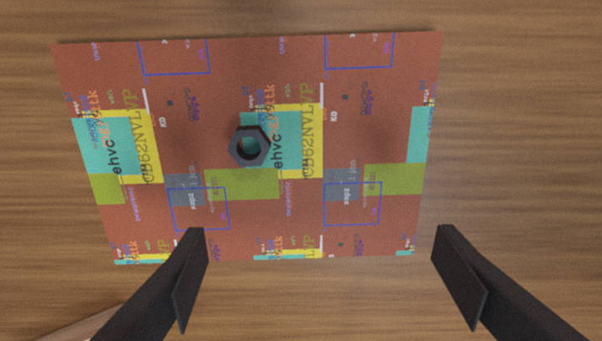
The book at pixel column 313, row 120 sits 16.9 centimeters from the camera.
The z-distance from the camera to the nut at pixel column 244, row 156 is 16.9 centimeters.
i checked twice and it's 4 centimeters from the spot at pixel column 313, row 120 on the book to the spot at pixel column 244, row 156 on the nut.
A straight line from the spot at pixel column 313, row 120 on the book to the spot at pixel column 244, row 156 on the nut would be 4 centimeters long.
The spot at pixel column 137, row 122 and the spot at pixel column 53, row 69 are 5 centimeters apart.
